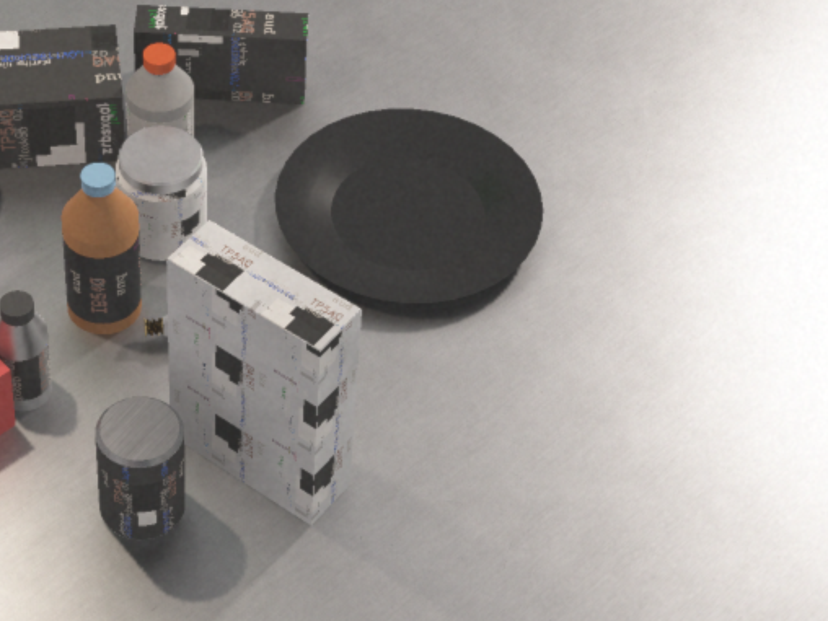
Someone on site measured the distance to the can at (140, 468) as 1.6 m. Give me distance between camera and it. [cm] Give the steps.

Distance from the camera = 160.0 cm (from the question)
So the depth is 160.0 cm.
